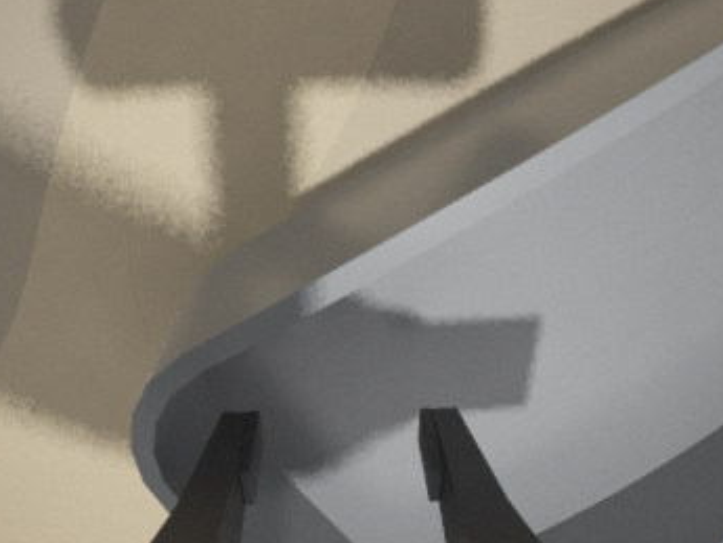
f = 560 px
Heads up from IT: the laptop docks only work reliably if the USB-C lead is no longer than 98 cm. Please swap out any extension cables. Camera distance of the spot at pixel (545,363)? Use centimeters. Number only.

12

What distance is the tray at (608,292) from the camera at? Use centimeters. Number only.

11

